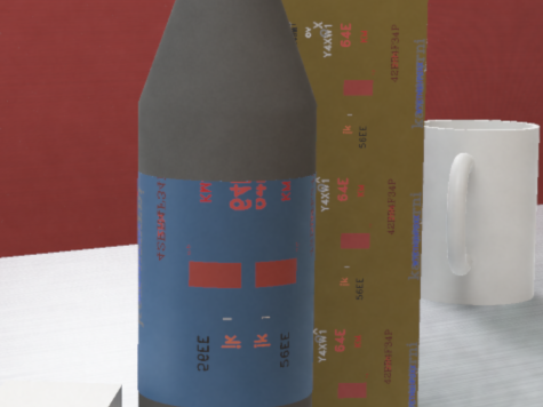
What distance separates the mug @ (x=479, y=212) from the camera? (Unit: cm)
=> 94.2
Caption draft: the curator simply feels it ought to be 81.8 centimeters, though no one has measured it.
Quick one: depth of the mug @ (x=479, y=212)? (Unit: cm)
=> 94.2
